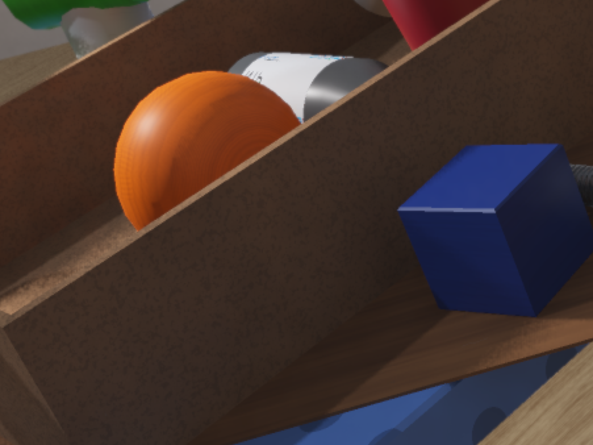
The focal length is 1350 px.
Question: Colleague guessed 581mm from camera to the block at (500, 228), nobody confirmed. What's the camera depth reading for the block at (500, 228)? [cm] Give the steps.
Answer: Real size ≈ 6.2 cm
Opposite edges: (419, 260), (582, 203)
Size in pixels = √((582 − 419)² + (260 − 203)²) = 173 px
Distance from the camera = focal length × real size ÷ size in pixels = 1350 × 6.2 ÷ 173 = 48.4 cm
